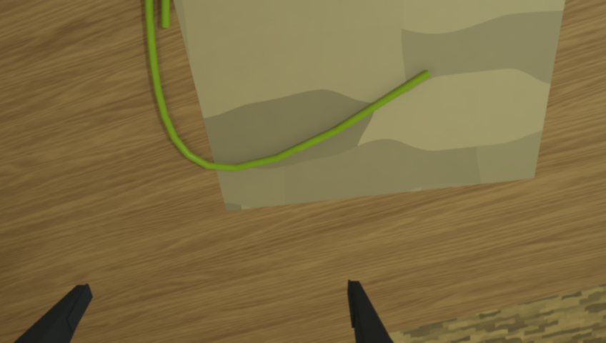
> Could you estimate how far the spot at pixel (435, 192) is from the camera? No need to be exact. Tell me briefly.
It's about 0.43 m away.
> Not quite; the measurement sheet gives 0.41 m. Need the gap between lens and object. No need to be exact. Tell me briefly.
Depth: 0.41 m.
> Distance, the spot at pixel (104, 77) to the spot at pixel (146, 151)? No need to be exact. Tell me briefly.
I get 0.07 m.
